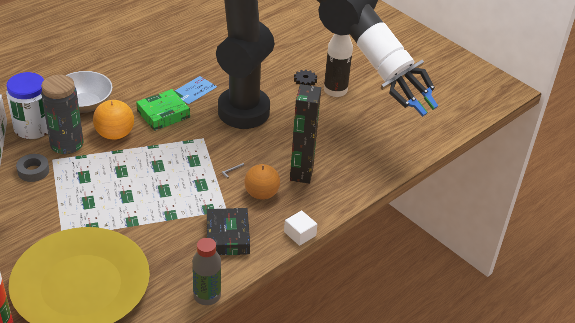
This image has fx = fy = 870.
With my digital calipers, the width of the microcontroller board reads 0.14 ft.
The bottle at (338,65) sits 6 ft from the camera.
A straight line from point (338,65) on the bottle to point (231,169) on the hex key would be 1.1 ft long.
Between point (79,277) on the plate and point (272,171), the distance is 1.3 ft.
